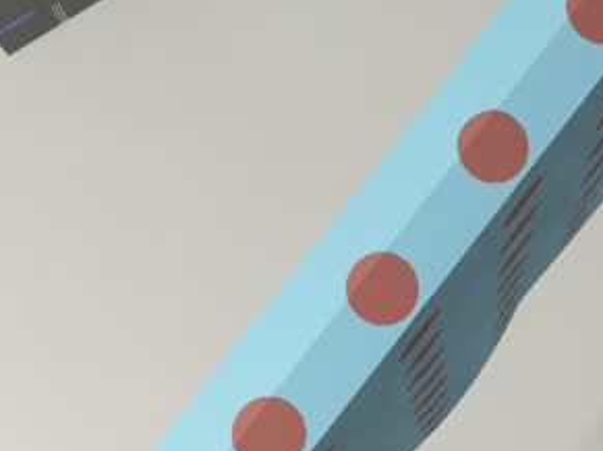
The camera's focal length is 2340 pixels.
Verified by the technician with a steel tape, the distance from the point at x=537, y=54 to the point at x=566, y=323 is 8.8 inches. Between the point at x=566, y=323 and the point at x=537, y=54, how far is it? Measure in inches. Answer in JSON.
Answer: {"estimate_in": 8.8}
